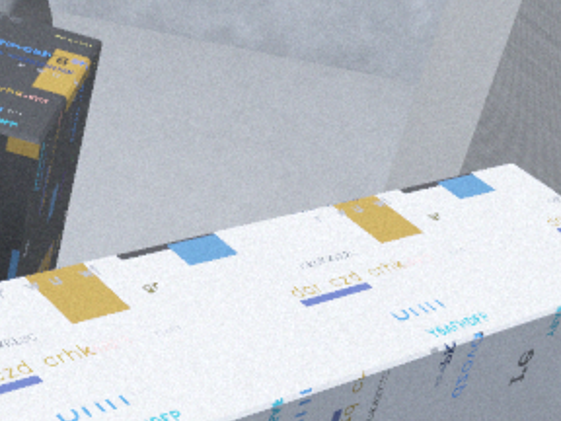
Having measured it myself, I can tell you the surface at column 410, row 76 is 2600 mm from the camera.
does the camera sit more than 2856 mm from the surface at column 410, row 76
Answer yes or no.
No

